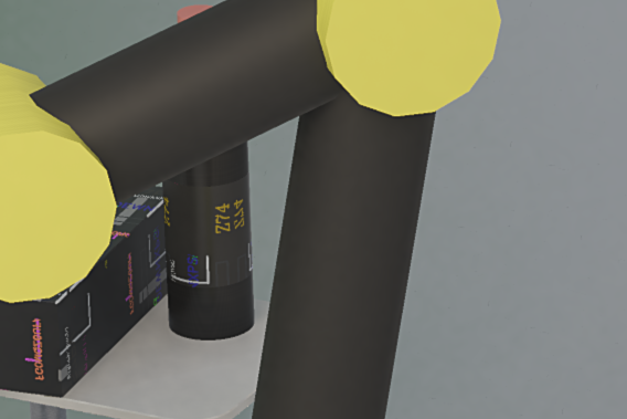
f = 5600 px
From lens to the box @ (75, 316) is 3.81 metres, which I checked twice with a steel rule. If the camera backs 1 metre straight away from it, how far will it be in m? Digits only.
4.81
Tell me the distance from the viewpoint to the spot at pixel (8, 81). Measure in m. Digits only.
3.34
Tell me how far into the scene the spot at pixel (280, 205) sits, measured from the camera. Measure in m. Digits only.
4.62
